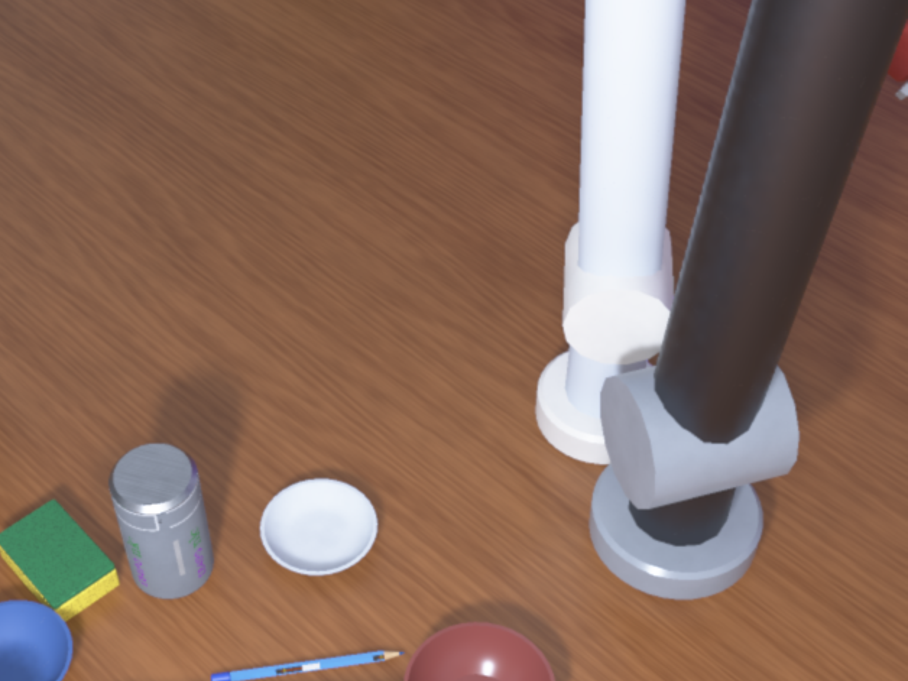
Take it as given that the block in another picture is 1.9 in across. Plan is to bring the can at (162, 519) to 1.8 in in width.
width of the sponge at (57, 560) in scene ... 2.3 in
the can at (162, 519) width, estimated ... 2.5 in
